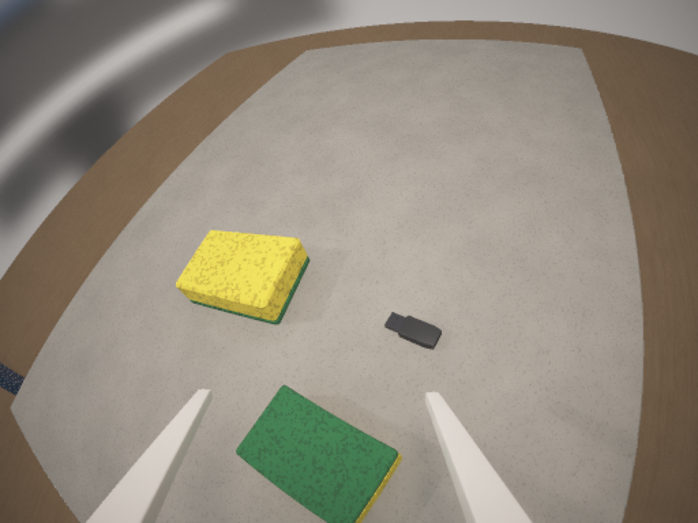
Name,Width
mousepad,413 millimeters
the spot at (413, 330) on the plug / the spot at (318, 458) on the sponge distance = 105 millimeters
